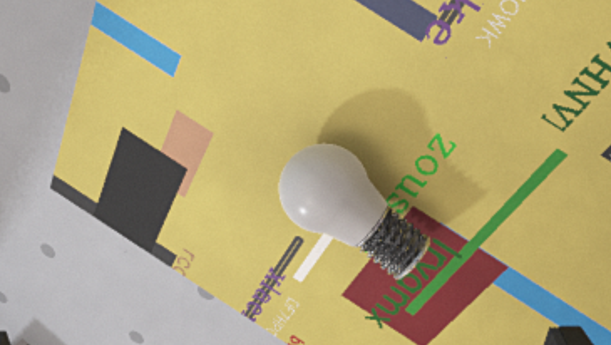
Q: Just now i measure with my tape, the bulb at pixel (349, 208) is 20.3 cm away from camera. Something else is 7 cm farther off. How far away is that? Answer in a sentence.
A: It works out to 27.3 cm.
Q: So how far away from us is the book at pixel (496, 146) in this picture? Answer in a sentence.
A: The camera sees the book at pixel (496, 146) at a depth of 20.3 cm.
